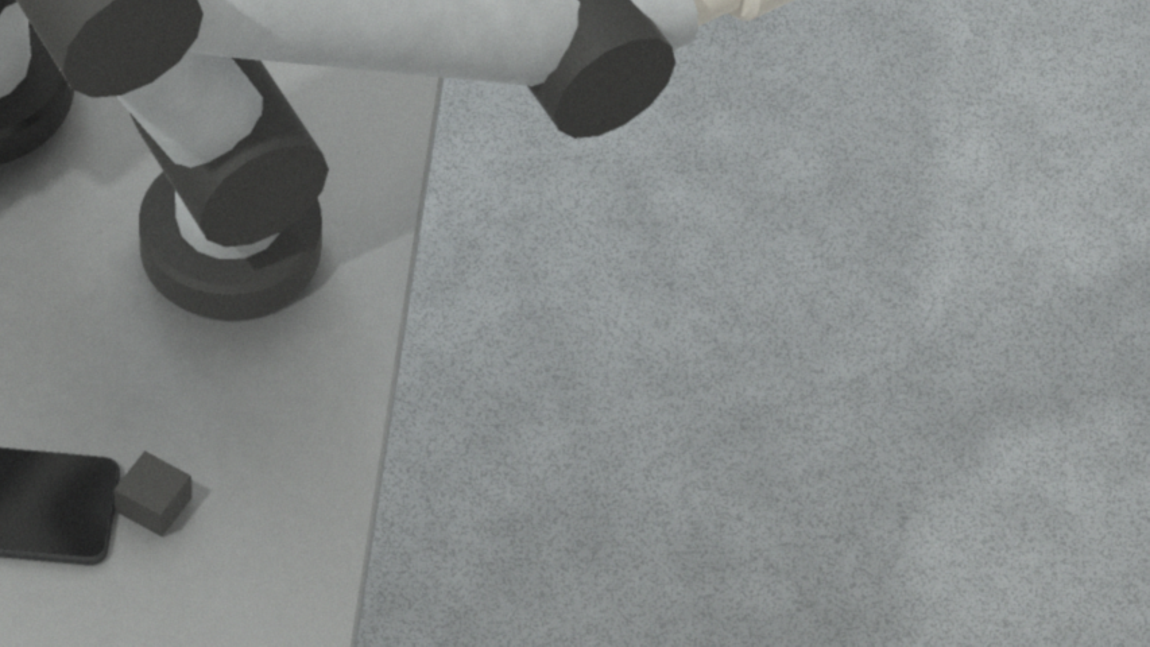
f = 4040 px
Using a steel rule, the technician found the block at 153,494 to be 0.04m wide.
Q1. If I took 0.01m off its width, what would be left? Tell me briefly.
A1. That would be 0.03m.

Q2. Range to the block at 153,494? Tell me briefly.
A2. The distance from the camera to the block at 153,494 is 2.44m.

